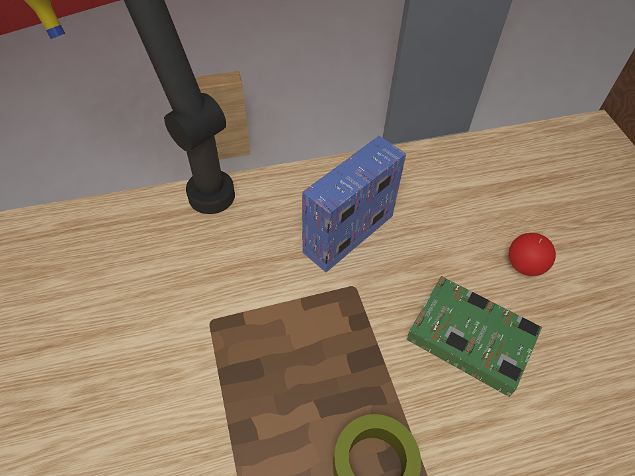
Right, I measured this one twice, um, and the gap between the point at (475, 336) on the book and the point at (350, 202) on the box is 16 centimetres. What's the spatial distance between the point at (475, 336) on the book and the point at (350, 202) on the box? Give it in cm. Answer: 16 centimetres
